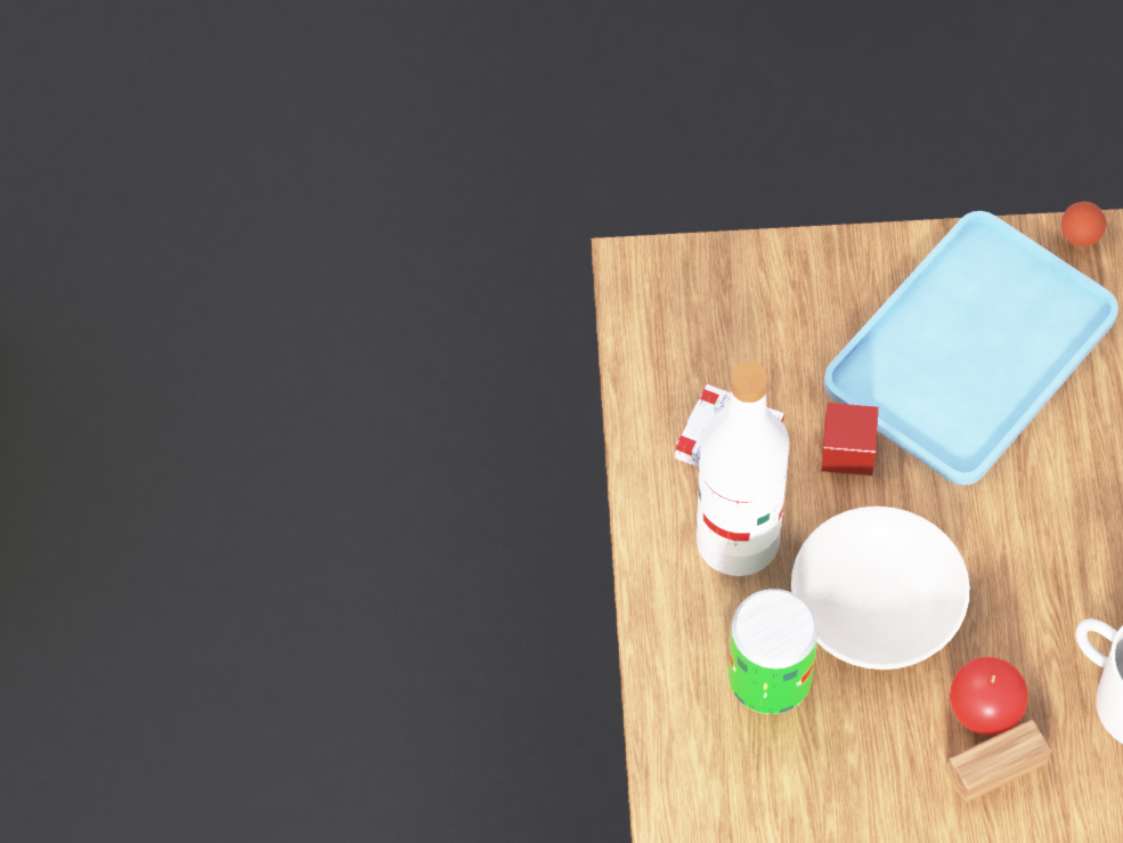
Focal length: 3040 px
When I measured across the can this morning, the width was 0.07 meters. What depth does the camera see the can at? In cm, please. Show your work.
True span ≈ 7.0 cm, as given
Endpoints: (731, 647), (814, 655)
Apparent span = √((814 - 731)² + (655 - 647)²) = 83 px
Depth = focal length × true span / apparent span = 3040 × 7.0 / 83 = 256.4 cm
